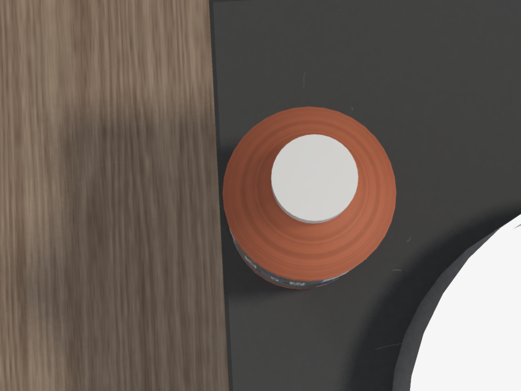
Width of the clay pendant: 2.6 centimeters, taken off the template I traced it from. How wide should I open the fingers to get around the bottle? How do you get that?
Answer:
Depth ≈ 59.7 cm
Opposite edges: (230, 232), (388, 157)
Apparent span = √((388 − 230)² + (232 − 157)²) = 175 px
Focal length ≈ 1560 px
Real span = depth × apparent span ÷ focal length = 59.7 × 175 ÷ 1560 = 6.7 cm
